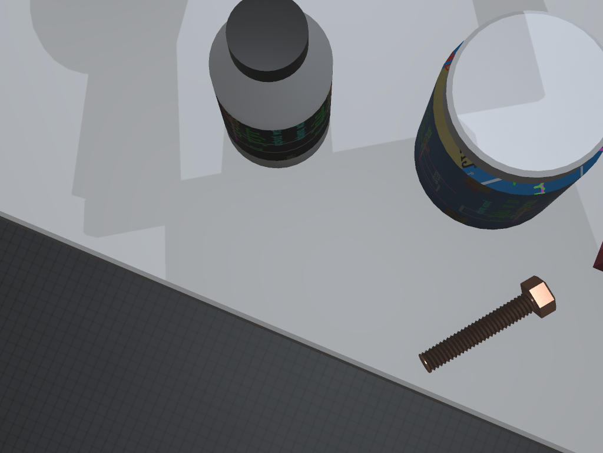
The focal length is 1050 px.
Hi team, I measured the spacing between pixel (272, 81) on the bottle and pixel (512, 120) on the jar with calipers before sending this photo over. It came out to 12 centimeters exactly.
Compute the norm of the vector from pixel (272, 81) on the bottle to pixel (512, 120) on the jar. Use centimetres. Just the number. 12
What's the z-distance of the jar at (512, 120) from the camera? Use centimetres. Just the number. 51.6
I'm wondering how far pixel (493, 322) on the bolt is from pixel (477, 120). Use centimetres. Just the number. 15.4
